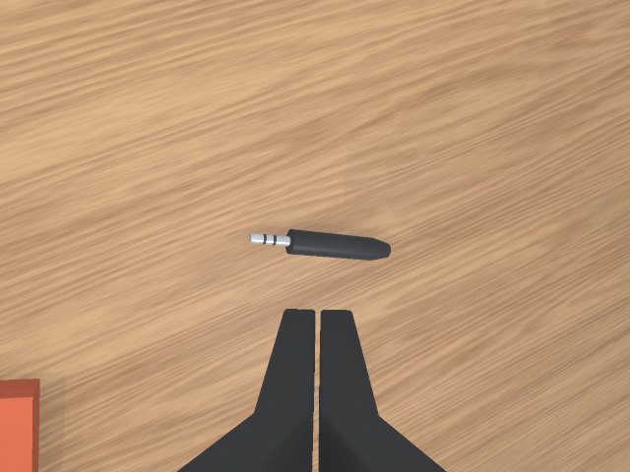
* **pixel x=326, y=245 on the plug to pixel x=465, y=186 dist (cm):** 6.5
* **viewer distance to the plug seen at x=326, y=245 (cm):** 13.8
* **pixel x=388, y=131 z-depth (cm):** 13.9
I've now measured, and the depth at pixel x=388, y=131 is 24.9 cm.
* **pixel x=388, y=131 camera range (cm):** 24.9
